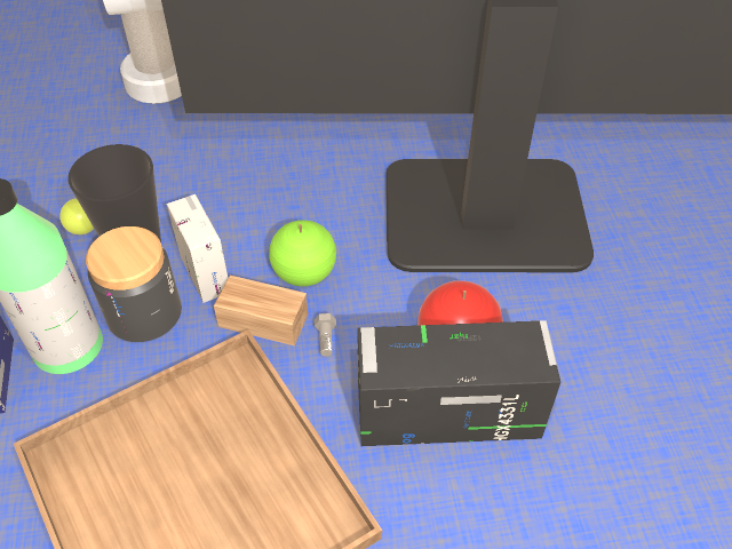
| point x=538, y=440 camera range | 73 cm |
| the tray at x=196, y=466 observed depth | 71 cm |
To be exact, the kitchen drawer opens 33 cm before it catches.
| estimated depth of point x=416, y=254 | 86 cm |
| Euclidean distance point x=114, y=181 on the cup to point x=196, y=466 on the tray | 32 cm |
